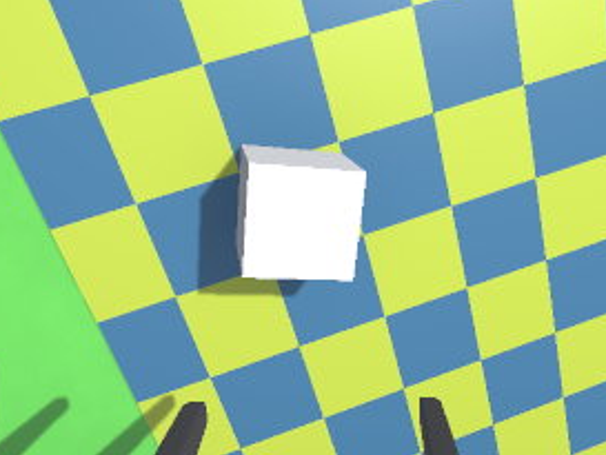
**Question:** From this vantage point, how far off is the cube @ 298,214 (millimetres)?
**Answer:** 206

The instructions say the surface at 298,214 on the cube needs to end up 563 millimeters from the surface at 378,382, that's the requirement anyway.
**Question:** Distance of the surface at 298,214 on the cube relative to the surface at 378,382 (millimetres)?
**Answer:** 113

